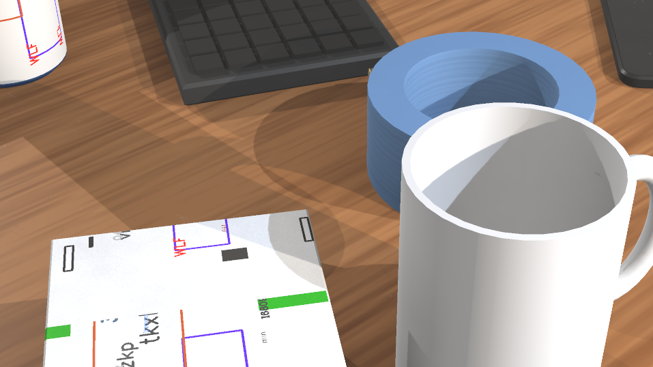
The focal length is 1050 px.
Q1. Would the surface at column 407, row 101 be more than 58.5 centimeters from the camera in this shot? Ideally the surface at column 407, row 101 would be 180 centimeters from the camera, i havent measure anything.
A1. No.

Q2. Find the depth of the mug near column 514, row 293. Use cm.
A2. Approximately 34.4 centimeters.

